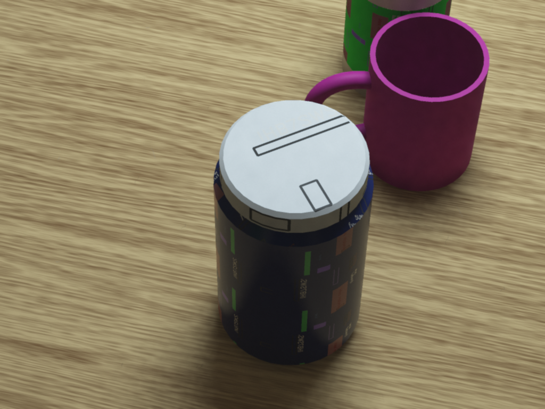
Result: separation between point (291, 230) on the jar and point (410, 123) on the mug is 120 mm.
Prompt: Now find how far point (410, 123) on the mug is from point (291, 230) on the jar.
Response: 120 mm

